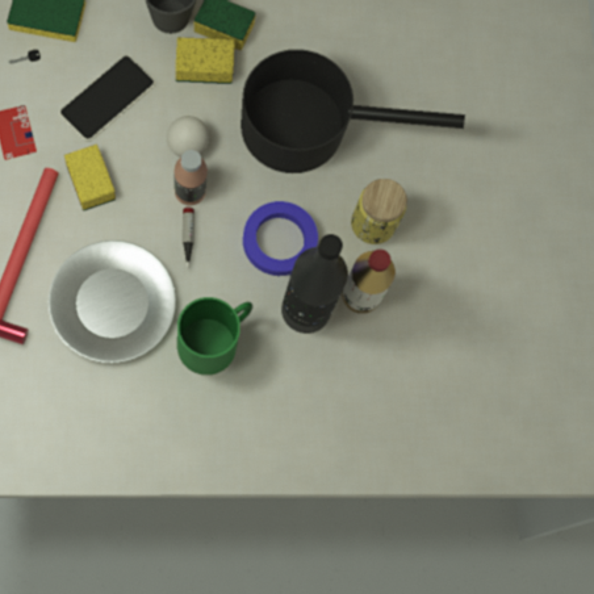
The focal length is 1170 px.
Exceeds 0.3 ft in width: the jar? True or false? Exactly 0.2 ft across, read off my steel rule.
False.
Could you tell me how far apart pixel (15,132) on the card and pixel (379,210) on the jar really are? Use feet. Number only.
1.7
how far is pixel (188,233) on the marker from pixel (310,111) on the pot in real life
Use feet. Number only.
0.8
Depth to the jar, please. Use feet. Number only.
5
